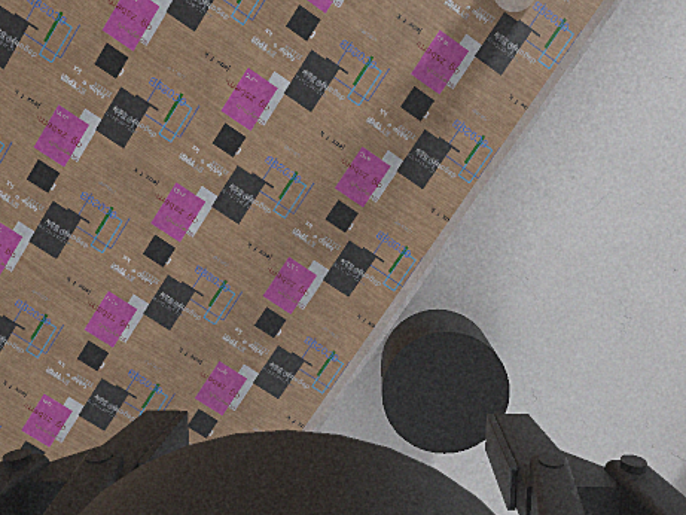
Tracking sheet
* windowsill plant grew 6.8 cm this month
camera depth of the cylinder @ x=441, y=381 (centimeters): 22
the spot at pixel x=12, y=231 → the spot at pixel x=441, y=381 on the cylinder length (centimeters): 126
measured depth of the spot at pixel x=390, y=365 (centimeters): 22
